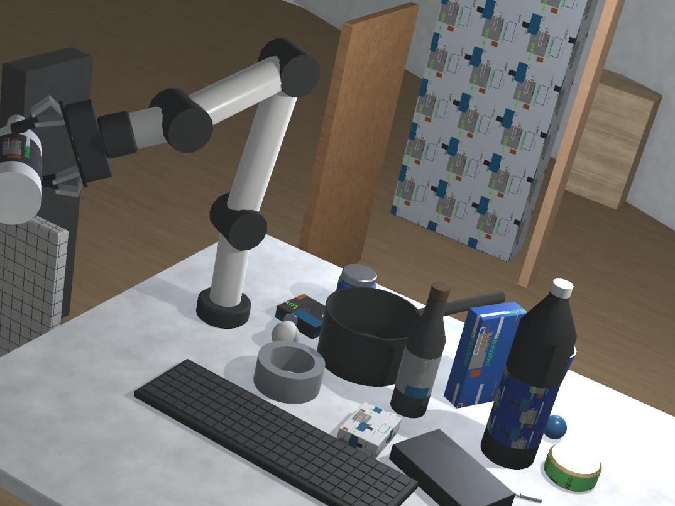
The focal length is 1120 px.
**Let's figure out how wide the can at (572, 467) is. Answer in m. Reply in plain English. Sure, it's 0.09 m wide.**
Based on your figure, 0.09 m.

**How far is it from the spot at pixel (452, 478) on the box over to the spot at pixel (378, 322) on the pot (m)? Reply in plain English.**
It comes to 0.46 m.

